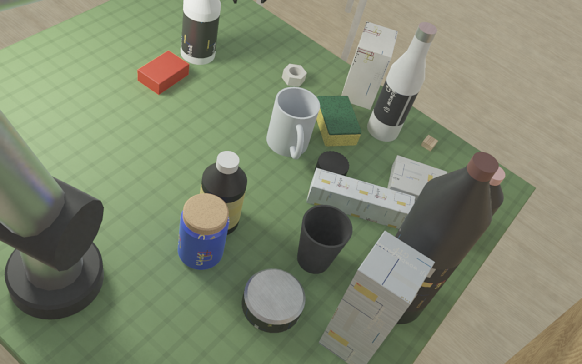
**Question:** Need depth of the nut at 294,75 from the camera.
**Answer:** 116.5 cm.

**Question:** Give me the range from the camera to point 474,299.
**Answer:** 190 cm.

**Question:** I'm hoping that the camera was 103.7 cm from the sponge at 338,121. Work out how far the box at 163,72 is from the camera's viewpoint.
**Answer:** 106.2 cm.

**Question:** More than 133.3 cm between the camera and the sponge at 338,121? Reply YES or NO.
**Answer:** NO.

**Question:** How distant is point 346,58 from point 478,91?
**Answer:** 59 cm.

